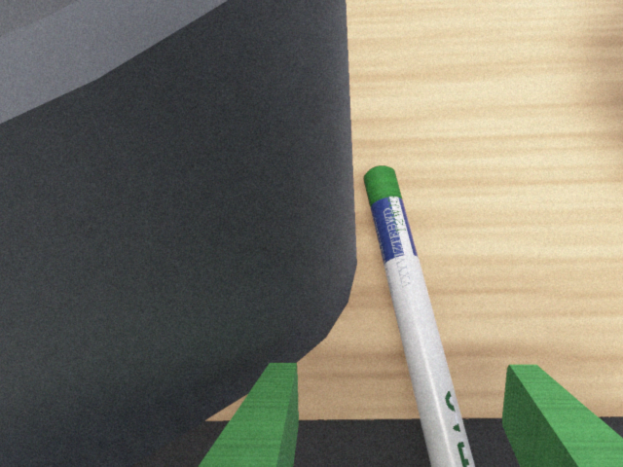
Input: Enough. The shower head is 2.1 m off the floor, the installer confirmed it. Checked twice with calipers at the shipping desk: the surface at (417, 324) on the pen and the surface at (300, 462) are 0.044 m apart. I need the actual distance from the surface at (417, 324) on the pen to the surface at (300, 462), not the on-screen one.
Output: 0.044 m
